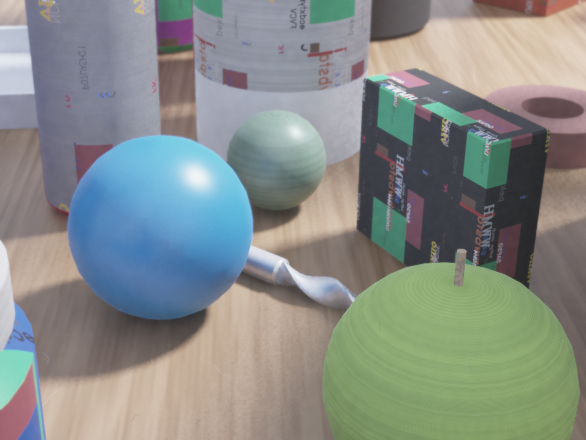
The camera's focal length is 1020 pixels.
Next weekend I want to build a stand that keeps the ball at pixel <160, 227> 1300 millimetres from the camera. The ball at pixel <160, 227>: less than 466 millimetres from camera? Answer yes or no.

Yes.

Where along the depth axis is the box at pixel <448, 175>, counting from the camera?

377 millimetres.

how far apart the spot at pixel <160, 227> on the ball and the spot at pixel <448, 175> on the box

110 millimetres.

